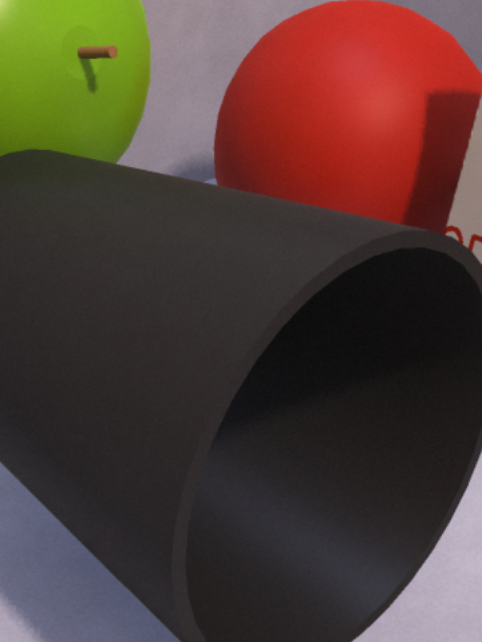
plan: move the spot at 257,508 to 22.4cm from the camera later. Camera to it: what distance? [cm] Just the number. 27.5
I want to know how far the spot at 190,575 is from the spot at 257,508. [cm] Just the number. 2.6
